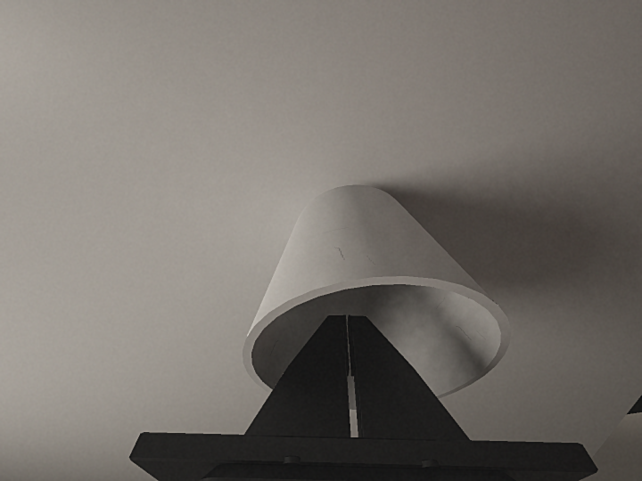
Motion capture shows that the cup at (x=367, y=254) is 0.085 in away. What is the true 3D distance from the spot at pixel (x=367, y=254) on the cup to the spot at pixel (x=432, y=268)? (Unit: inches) Straight line: 0.7 in.
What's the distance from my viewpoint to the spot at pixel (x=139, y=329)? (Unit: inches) I'd estimate 8.3 in.
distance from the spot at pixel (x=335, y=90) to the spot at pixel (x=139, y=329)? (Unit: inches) Approximately 8.7 in.
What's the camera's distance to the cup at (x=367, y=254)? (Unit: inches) 0.085 in can't be right. It looks like about 3 in.
